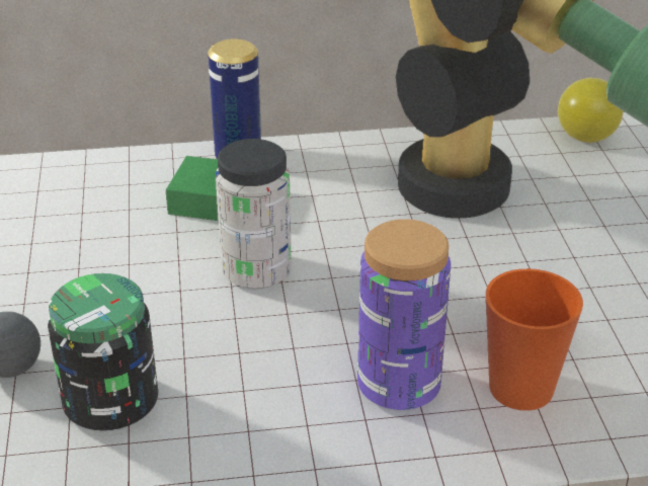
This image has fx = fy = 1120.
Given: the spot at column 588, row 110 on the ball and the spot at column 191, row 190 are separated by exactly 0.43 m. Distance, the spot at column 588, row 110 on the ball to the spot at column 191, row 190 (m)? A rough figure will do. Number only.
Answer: 0.43
